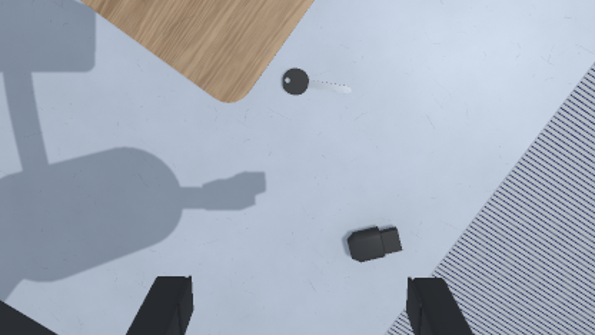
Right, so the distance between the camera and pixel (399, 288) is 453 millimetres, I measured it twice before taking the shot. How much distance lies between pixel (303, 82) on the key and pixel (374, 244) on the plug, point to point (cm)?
It comes to 14.8 centimetres.
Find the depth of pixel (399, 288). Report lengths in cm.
From what you told me, 45.3 centimetres.
